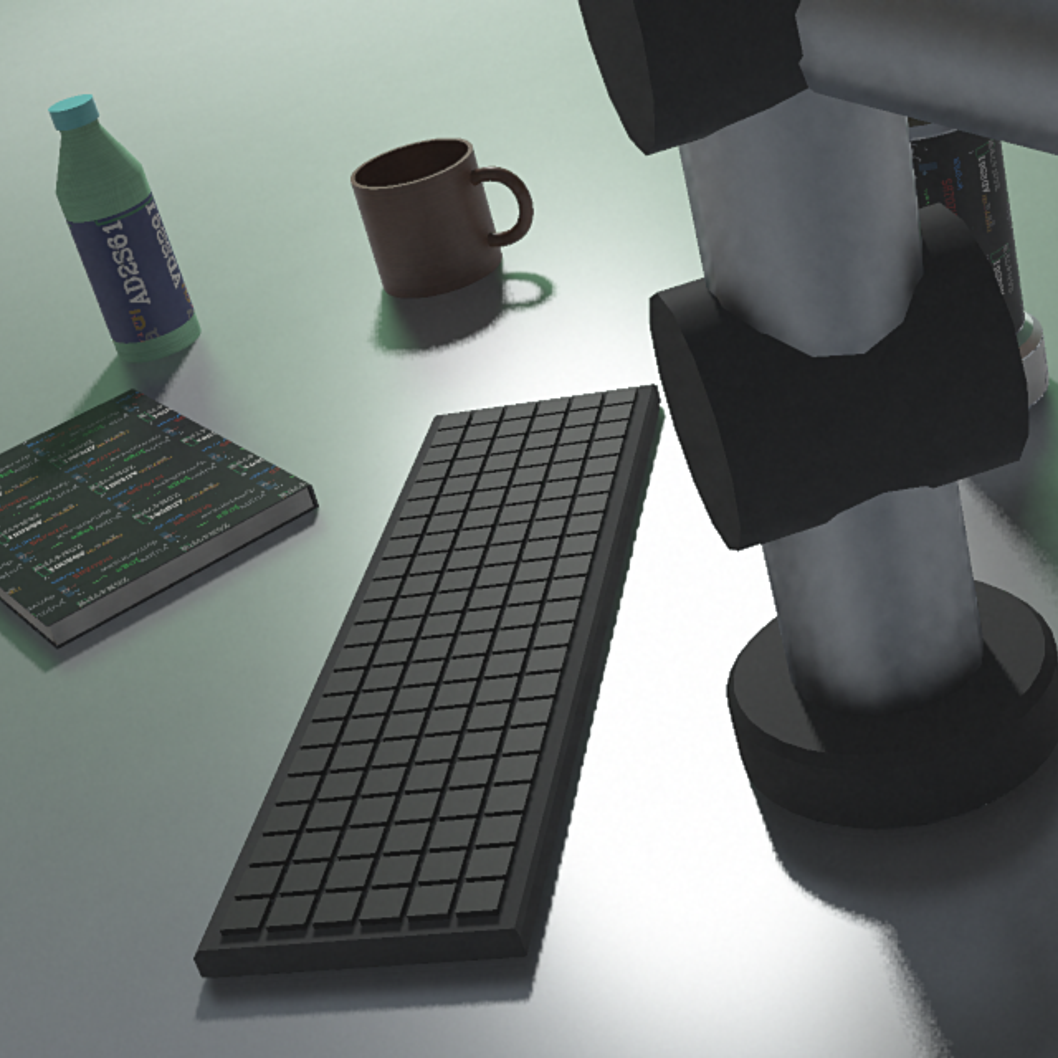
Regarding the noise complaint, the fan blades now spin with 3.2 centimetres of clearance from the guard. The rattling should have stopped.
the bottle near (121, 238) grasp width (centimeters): 5.7
